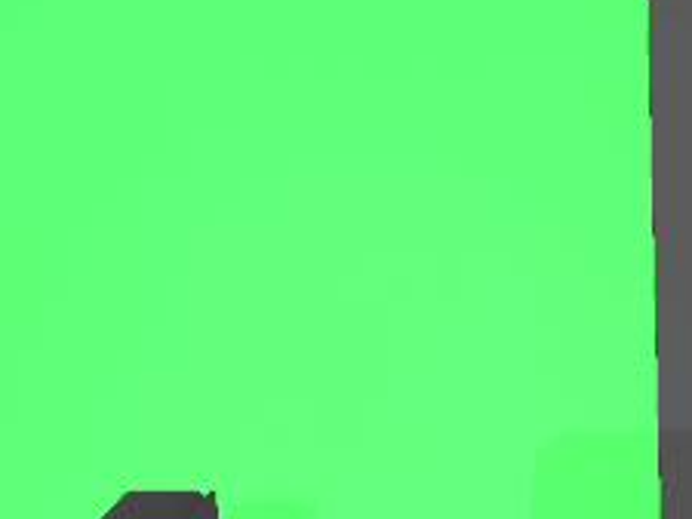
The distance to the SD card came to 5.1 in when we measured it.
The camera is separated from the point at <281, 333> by 5.9 in.
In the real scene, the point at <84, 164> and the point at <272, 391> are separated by 1.4 in, point to point.
